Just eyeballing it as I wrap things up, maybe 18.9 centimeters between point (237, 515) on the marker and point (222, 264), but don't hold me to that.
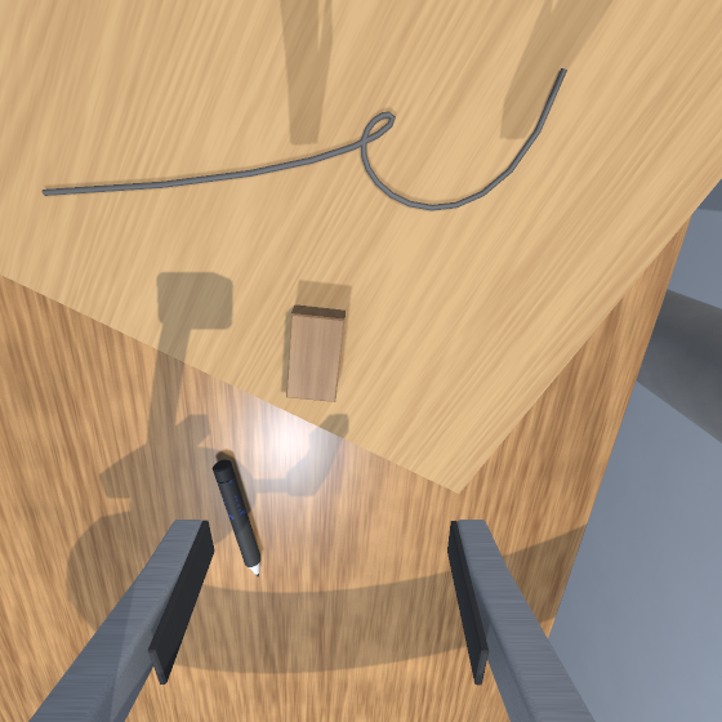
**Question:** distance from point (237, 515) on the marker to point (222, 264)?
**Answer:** 16.7 centimeters

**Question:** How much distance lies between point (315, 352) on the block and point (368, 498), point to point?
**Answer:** 12.5 centimeters

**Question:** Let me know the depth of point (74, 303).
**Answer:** 24.6 centimeters

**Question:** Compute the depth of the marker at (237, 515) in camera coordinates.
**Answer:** 29.6 centimeters

